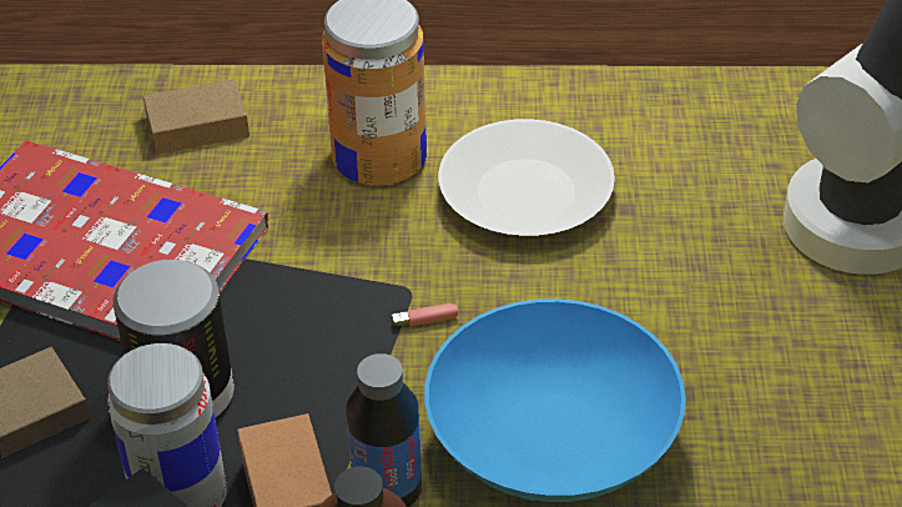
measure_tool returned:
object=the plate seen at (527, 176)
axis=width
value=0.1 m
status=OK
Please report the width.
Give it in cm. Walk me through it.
Actual span = 10.0 cm (as stated)
So the width is 10.0 cm.
